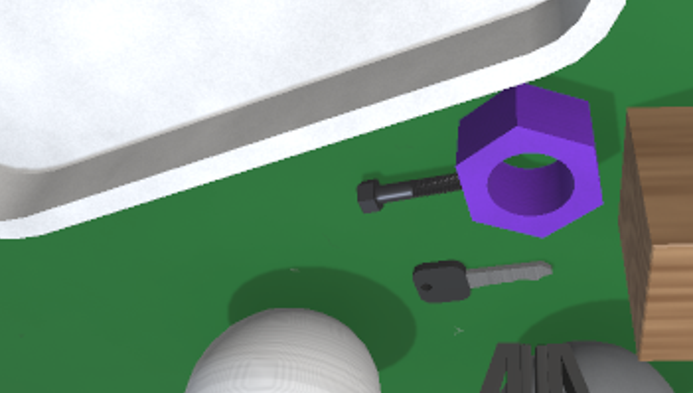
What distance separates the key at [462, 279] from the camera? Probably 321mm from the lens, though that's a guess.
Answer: Around 273mm
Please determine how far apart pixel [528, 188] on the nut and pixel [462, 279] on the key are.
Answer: Around 55mm
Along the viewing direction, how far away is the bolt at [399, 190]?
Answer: Around 242mm
